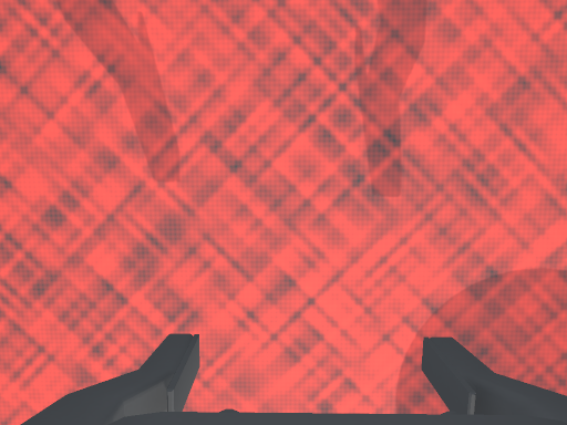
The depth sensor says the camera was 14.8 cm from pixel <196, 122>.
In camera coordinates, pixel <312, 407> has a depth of 16.1 cm.
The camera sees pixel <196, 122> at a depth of 14.8 cm.
